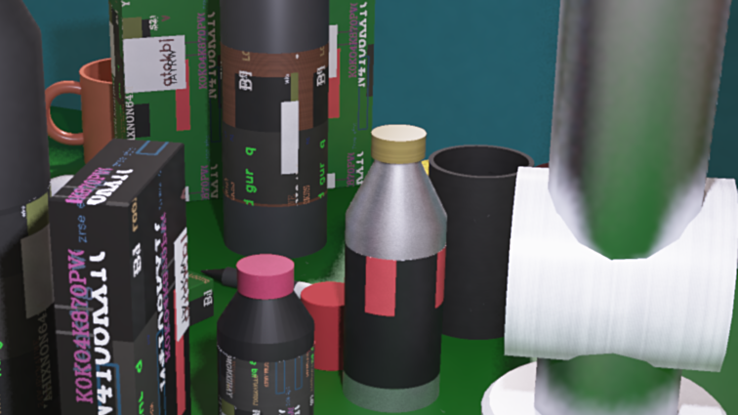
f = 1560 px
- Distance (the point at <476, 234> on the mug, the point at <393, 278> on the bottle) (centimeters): 12
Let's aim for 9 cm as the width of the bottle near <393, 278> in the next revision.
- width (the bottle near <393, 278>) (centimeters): 6
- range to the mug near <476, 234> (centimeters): 96
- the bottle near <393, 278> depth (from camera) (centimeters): 86
